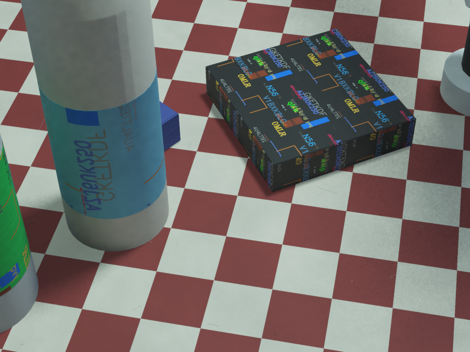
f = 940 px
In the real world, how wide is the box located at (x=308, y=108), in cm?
I'd say 14.7 cm.

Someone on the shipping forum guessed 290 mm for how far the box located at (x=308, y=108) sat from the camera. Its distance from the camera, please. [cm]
Roughly 85 cm.

